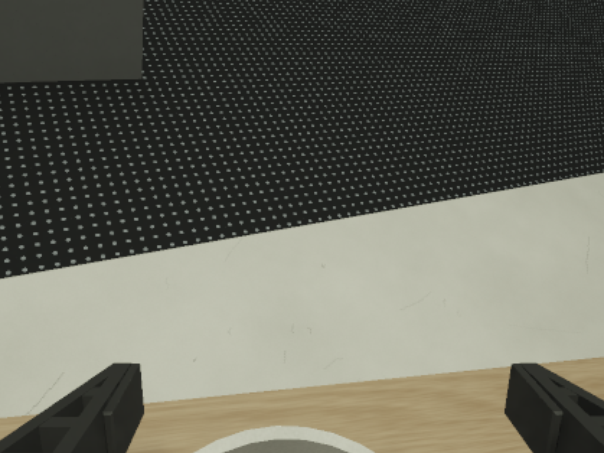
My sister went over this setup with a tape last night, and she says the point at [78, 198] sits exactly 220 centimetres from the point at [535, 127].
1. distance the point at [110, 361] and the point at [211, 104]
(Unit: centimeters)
188.8cm
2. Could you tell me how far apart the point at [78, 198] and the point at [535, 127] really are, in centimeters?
220cm
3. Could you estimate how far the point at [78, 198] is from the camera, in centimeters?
154.2cm
